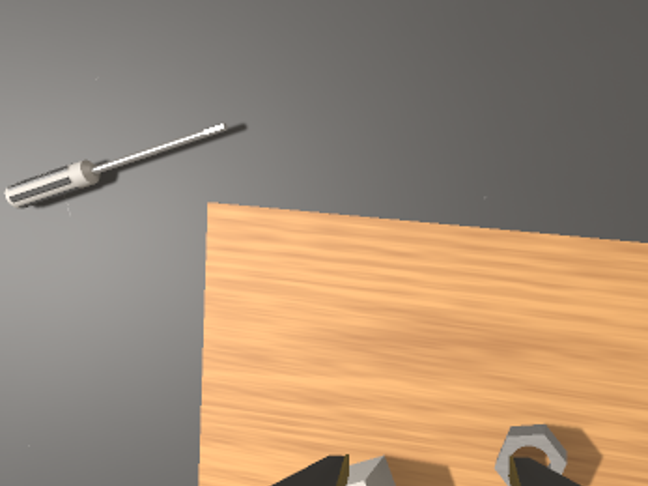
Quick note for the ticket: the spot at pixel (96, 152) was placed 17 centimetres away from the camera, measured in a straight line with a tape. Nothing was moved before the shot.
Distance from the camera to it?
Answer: The spot at pixel (96, 152) is at a depth of 17 centimetres.
